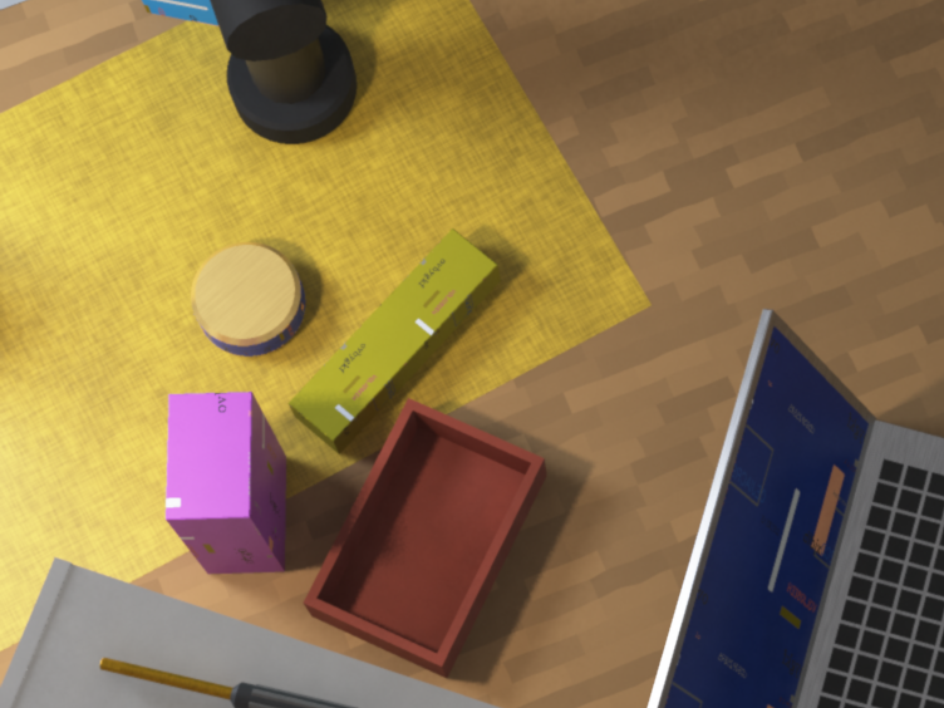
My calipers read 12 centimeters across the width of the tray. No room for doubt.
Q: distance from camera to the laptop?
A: 178.6 centimeters from the camera.
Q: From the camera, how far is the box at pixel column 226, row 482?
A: 166 centimeters.
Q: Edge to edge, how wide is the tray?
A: 12 centimeters
